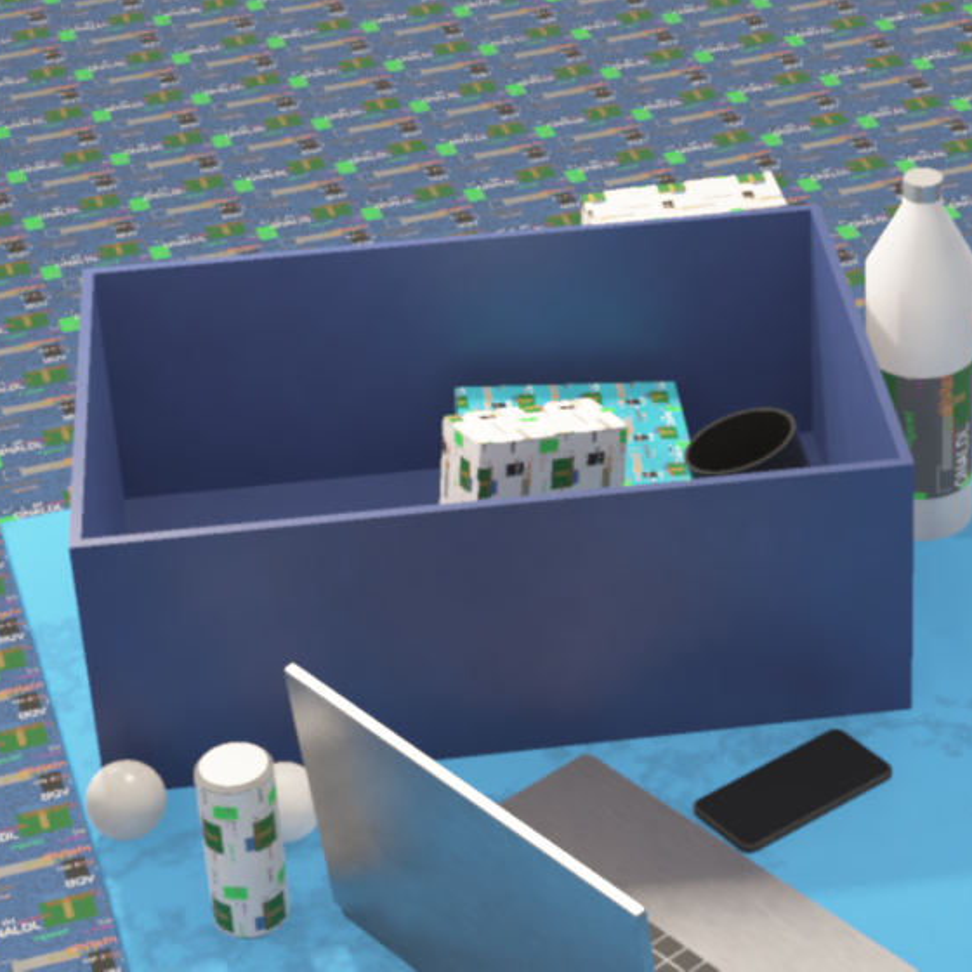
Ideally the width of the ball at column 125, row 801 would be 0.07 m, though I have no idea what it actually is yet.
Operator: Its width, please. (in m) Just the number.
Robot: 0.06
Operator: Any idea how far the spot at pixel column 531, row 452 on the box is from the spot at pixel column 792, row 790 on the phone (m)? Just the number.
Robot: 0.32
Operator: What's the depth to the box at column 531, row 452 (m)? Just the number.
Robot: 2.41
